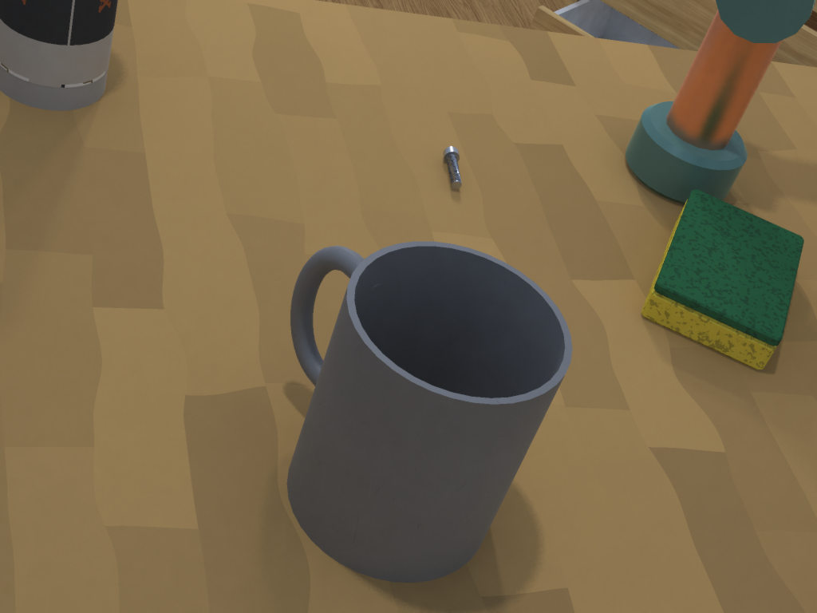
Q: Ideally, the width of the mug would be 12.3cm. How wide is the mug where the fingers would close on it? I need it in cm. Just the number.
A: 9.6
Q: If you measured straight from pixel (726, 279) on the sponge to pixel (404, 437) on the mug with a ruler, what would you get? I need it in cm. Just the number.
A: 29.9
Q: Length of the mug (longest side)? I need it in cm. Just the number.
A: 13.7
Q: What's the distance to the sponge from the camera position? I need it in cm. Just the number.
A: 70.3
